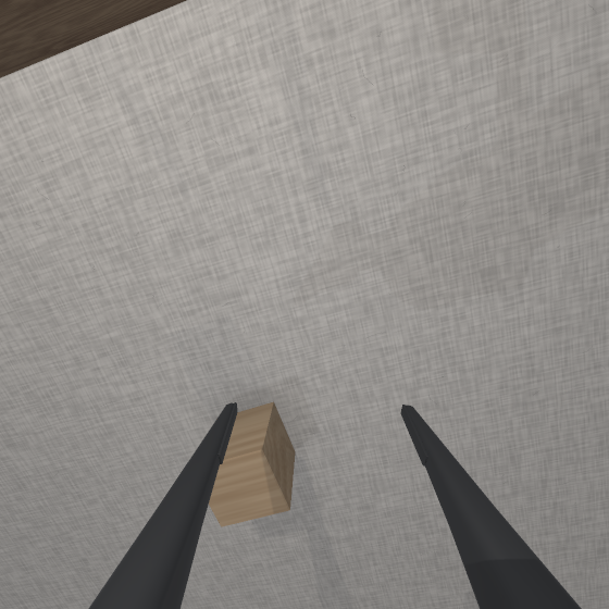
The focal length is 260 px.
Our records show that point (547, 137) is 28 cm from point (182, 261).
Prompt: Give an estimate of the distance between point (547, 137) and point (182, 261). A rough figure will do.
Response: 28 cm.

